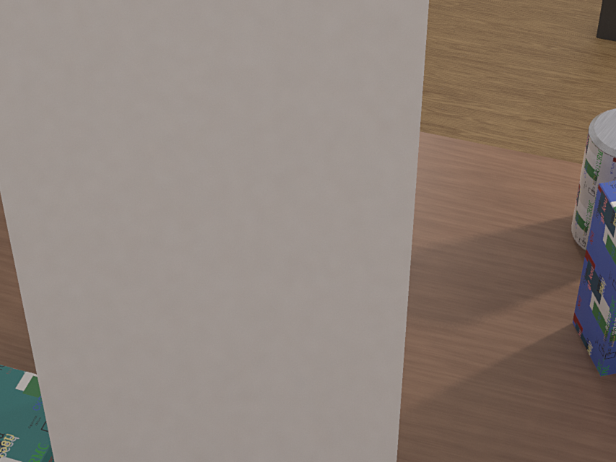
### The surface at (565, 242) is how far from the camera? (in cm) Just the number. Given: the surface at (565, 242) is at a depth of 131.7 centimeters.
131.7

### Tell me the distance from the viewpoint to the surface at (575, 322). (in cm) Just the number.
123.7

